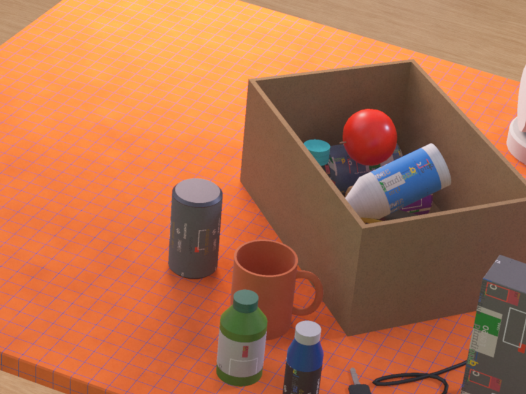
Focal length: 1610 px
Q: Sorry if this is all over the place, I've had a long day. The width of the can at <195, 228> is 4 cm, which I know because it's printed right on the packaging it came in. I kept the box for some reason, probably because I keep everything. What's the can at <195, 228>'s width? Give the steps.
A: True span = 4.0 cm (your figure)
Answer: 4.0 cm
